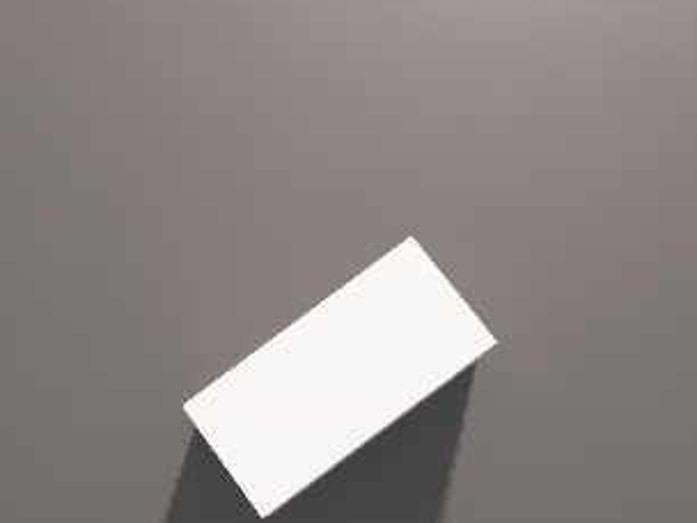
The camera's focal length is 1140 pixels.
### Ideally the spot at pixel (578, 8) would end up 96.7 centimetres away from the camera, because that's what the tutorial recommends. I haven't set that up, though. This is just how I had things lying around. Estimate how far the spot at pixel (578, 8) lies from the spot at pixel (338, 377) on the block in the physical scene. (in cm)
I get 19 centimetres.

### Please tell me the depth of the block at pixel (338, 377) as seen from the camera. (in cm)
Its depth is about 39.3 centimetres.

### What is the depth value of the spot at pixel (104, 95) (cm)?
It's about 46.5 centimetres away.

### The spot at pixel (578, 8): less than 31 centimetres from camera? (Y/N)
N

